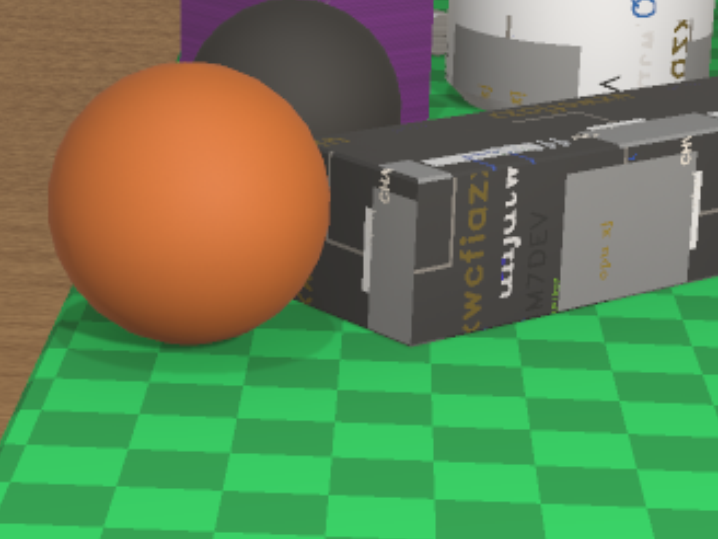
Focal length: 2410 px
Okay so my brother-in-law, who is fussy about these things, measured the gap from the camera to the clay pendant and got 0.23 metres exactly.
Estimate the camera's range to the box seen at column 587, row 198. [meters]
About 0.554 metres

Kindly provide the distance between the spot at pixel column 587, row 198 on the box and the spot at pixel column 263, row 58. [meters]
About 0.096 metres

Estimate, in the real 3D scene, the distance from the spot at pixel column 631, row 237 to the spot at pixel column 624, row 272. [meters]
About 0.009 metres

